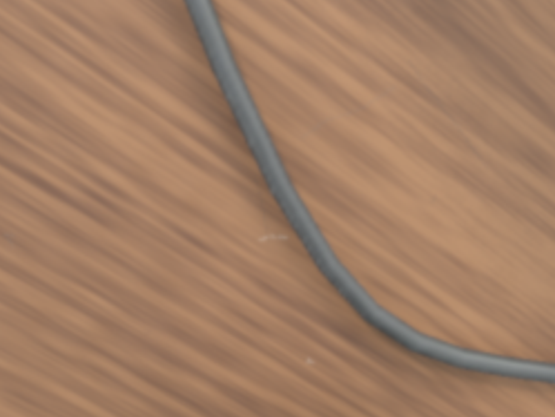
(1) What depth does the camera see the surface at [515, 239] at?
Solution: 10.3 centimeters.
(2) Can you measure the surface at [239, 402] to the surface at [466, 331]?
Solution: 4.4 centimeters.
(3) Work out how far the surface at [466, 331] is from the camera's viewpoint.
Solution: 10.6 centimeters.
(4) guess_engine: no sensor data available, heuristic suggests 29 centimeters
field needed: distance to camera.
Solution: 10.6 centimeters.
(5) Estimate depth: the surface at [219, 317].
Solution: 9.9 centimeters.
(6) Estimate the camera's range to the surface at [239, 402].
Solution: 10.3 centimeters.
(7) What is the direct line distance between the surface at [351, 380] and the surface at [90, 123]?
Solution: 6.5 centimeters.
